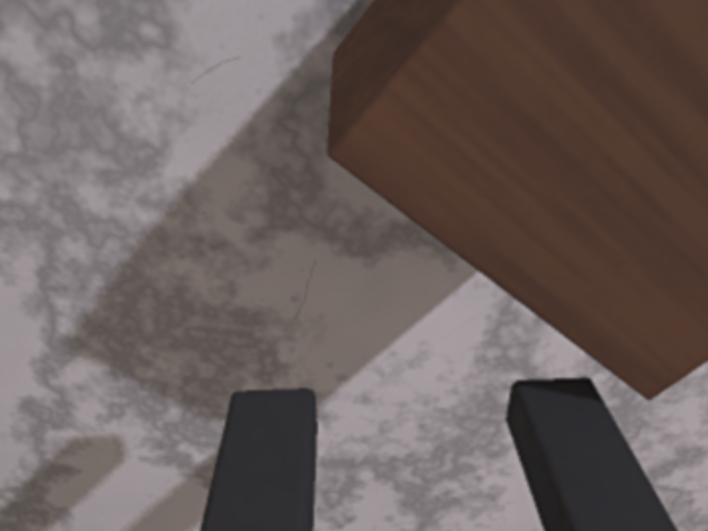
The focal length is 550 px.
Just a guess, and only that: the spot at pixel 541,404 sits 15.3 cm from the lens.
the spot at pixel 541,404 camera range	8.7 cm
